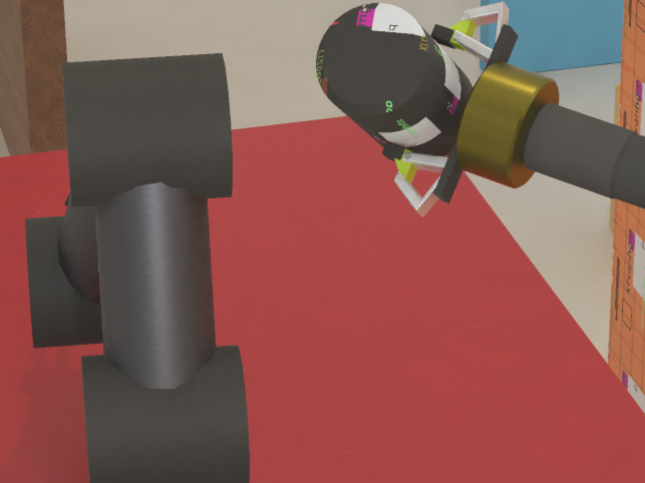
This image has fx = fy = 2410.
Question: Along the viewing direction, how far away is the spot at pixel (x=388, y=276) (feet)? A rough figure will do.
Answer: 7 ft

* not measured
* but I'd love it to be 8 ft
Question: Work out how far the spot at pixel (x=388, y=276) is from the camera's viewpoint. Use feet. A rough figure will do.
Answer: 7 ft

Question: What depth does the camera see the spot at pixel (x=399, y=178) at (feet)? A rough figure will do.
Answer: 5 ft

